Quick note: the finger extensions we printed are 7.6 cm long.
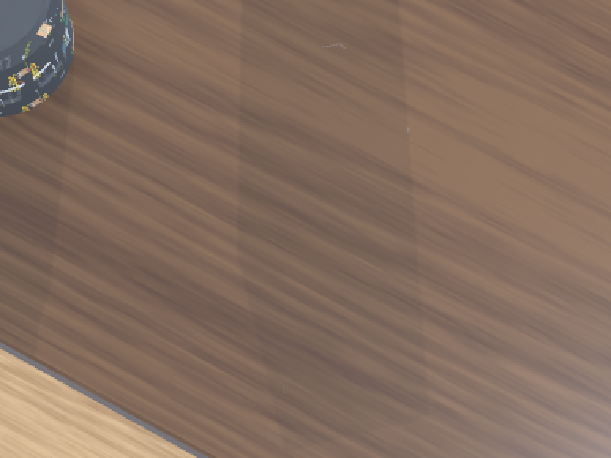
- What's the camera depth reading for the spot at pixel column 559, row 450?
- roughly 118.2 cm
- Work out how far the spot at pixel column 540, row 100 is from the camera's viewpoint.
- roughly 123.5 cm
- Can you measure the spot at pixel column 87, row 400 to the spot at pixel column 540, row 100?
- roughly 95.3 cm
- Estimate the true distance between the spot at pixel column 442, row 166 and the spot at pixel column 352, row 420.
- roughly 15.2 cm
